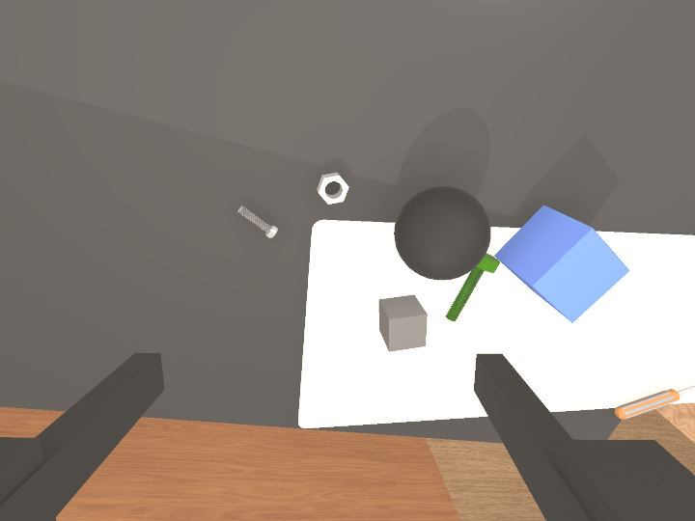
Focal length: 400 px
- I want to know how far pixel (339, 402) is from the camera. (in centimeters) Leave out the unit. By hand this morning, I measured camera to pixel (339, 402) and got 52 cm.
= 52
